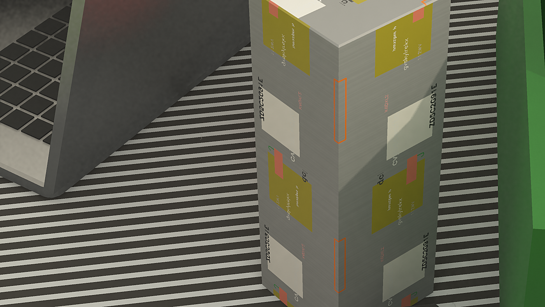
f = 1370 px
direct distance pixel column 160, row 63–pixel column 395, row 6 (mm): 255
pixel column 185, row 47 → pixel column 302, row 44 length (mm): 250
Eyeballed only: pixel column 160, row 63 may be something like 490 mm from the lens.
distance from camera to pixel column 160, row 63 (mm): 865
